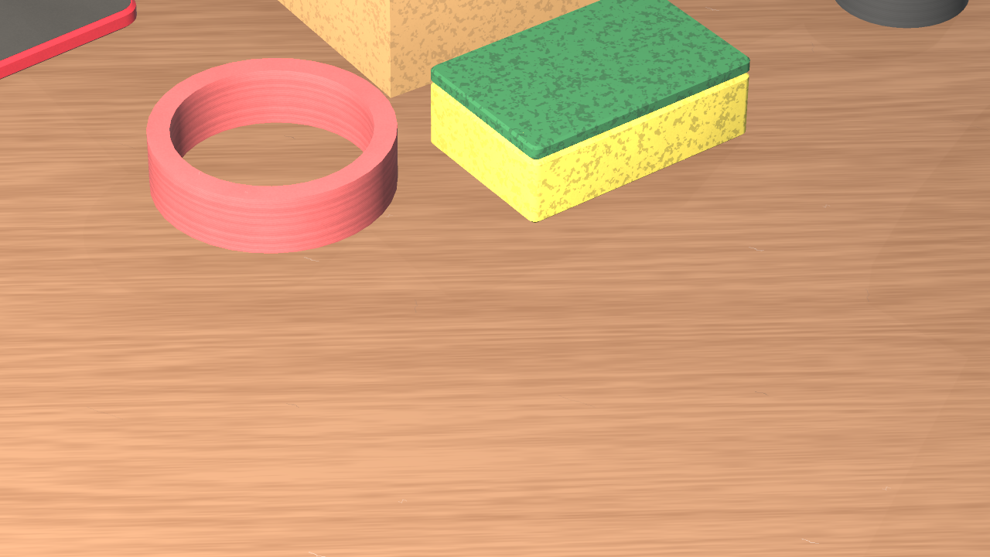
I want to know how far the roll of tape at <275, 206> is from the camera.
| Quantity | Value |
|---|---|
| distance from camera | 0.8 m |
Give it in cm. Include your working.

Depth = 80.0 cm (given)
There's nothing to calculate: the depth is 80.0 cm.
